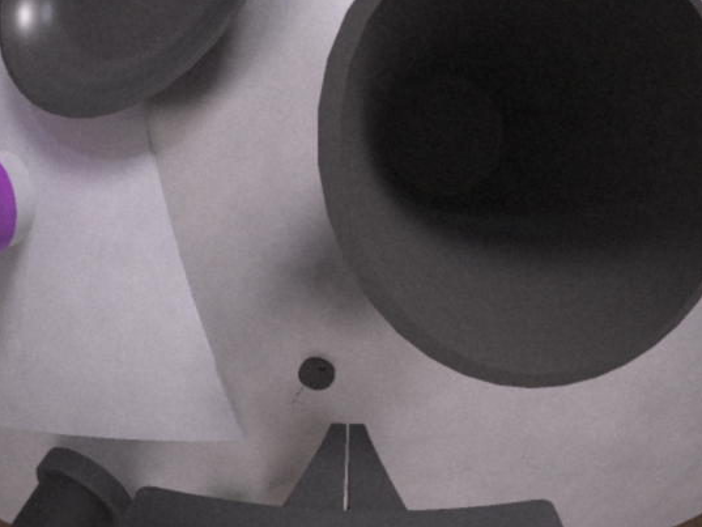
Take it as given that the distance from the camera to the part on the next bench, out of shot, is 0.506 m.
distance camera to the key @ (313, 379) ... 0.194 m
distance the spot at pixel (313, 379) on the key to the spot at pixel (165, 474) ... 0.15 m
